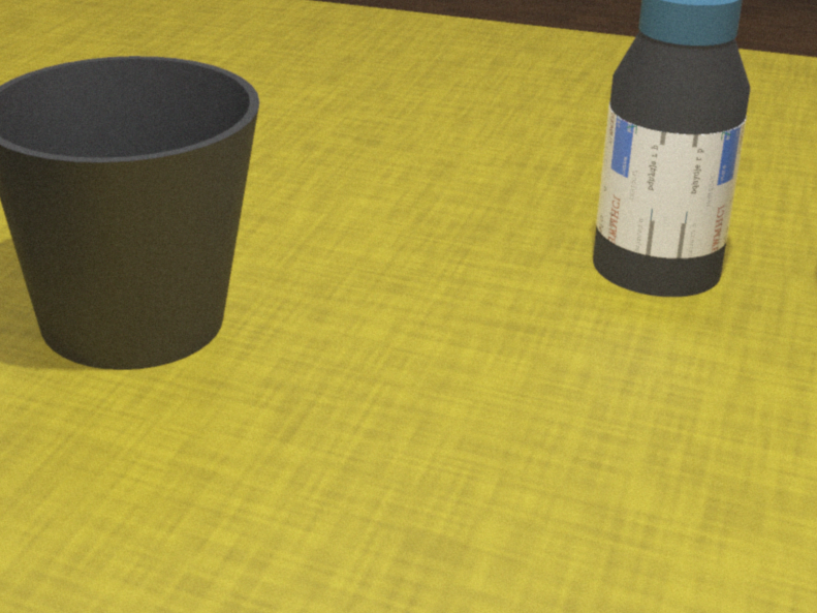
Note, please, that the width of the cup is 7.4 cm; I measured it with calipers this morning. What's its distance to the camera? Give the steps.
Physical span: about 7.4 cm, as given
Opposite edges: (13, 243), (247, 173)
Span in pixels = sqrt((247 - 13)^2 + (243 - 173)^2) = 244 px
Focal length: about 1300 px
Depth = focal length * physical span / span in pixels = 1300 * 7.4 / 244 = 39.4 cm
